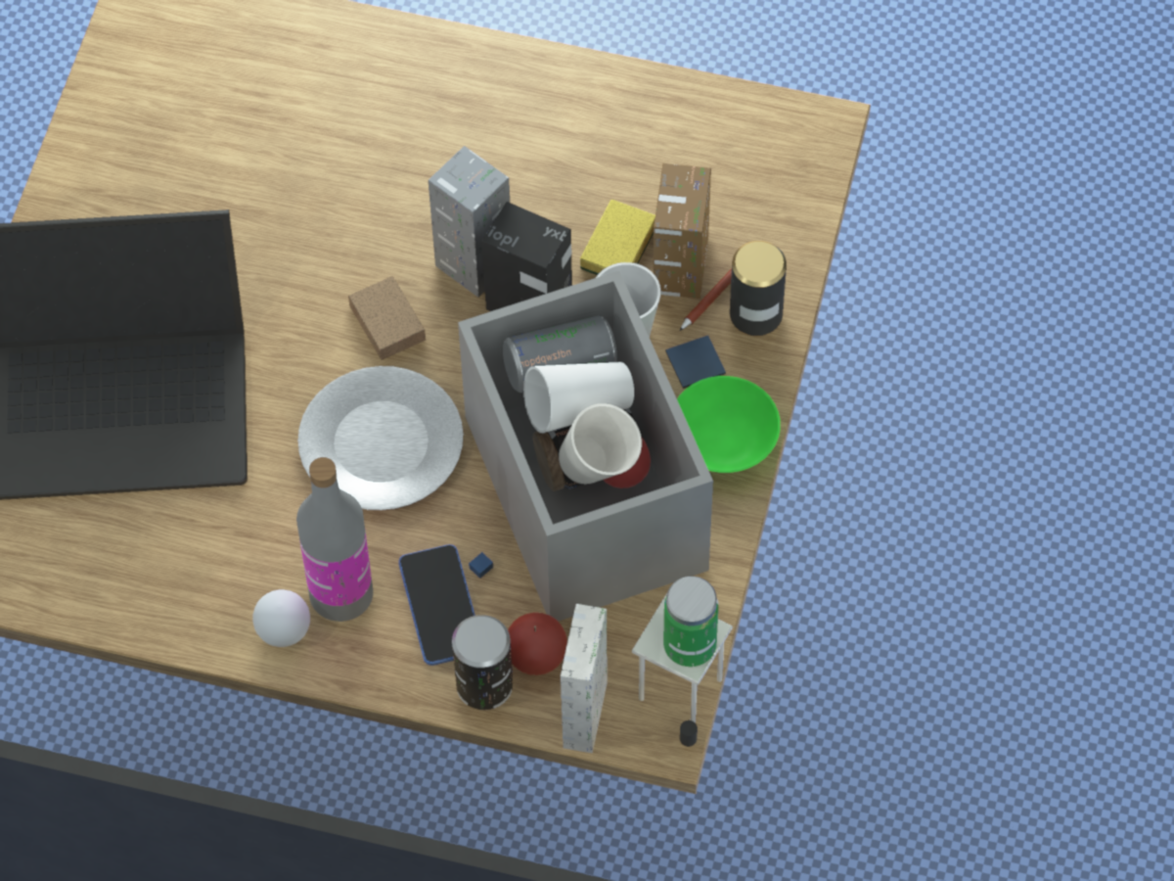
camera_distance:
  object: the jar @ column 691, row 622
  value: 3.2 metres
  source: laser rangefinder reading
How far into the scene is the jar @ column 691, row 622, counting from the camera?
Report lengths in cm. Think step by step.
Depth = 320.0 cm (as stated)
So the depth is 320.0 cm.
